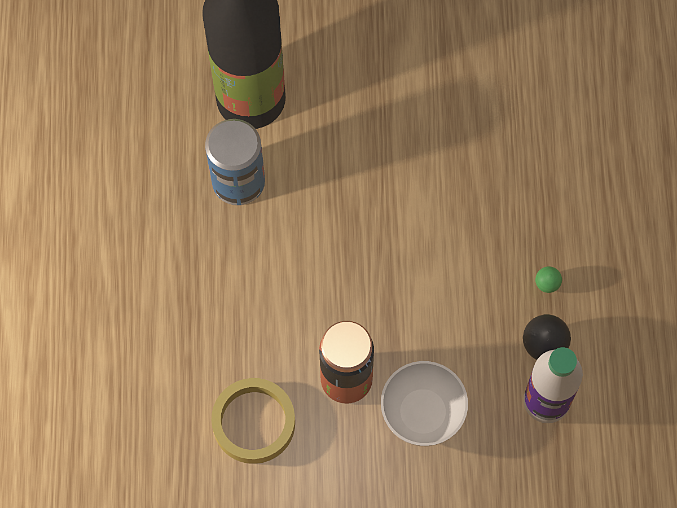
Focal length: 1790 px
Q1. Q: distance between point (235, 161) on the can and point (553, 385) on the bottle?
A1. ~1.5 feet

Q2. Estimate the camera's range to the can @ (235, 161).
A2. ~6.9 feet

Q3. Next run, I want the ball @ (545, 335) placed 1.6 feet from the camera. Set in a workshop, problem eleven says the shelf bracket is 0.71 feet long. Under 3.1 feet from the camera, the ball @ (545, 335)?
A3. No

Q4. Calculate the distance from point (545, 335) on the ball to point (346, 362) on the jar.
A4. ~0.8 feet

